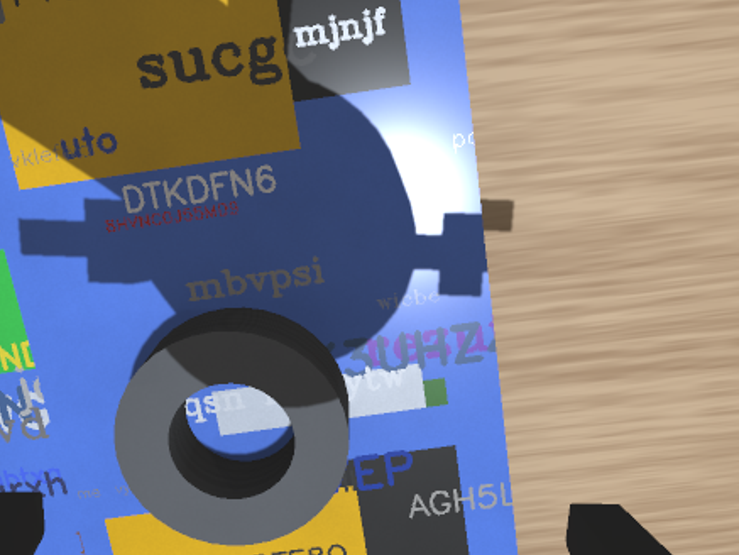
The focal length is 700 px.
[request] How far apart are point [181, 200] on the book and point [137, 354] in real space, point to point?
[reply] Approximately 0.045 m.
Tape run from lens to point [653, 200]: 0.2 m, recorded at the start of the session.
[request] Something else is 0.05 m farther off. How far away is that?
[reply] 0.25 m.
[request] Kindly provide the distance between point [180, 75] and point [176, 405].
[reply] Approximately 0.076 m.
